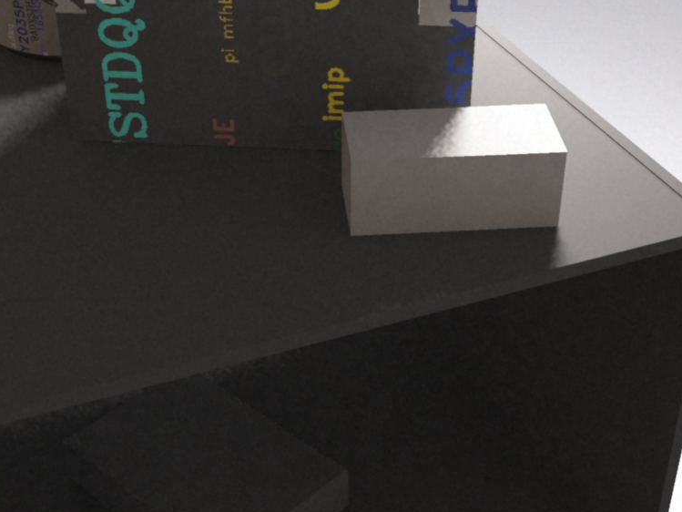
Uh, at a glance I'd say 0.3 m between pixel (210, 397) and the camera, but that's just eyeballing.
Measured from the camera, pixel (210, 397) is 0.59 m away.
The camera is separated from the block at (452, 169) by 0.41 m.
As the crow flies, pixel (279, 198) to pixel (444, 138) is 0.06 m.
